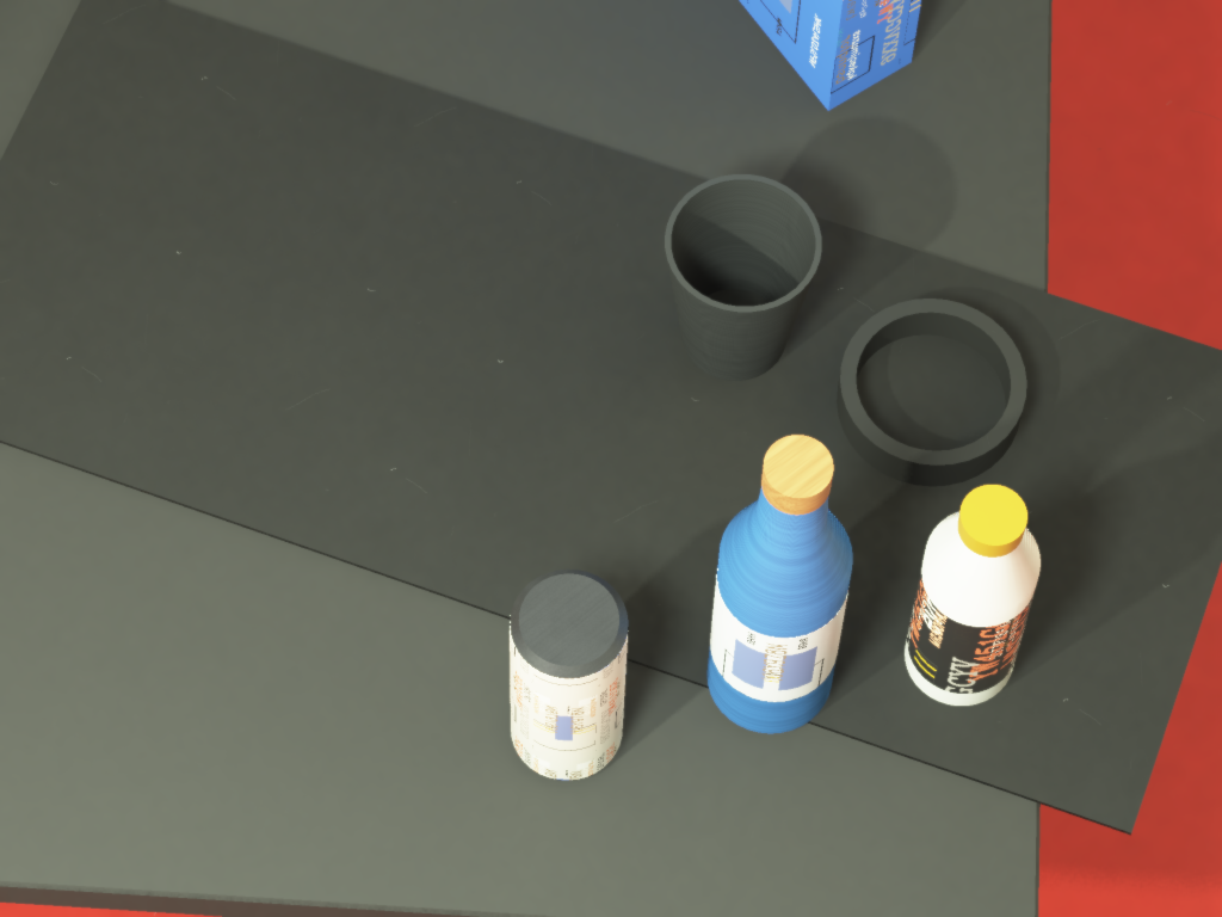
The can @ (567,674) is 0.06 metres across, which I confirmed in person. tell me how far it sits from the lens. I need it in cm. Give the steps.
True span = 6.0 cm (your figure)
Edges: (510, 675), (624, 675)
Span in pixels = 624 − 510 = 114 px
Focal length ≈ 4030 px
Distance = focal length × true span ÷ span in pixels = 4030 × 6.0 ÷ 114 = 212.1 cm
